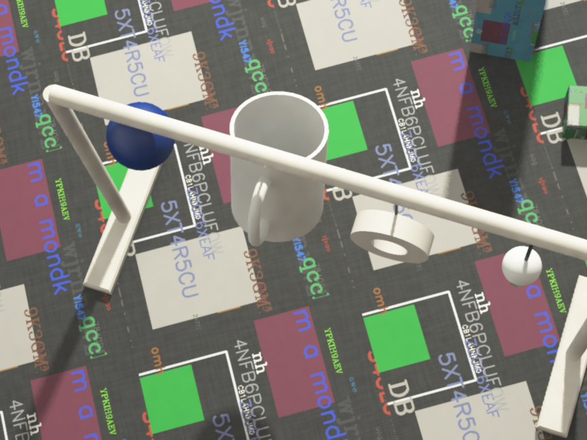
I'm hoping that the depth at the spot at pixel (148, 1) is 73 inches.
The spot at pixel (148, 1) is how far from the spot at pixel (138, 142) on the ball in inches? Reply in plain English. About 17 inches, straight-line.
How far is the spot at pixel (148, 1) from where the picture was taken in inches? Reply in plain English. 57.3 inches or so.
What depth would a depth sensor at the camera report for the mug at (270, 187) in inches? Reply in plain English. Roughly 42.6 inches from the viewpoint.
